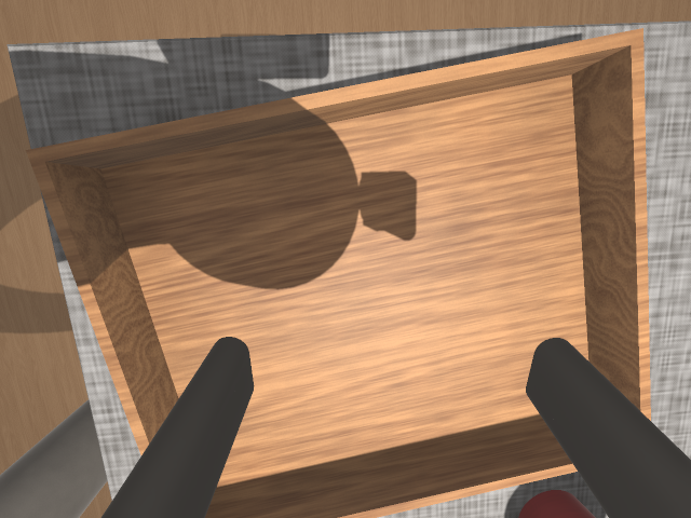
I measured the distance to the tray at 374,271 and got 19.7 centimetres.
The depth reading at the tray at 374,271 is 19.7 centimetres.
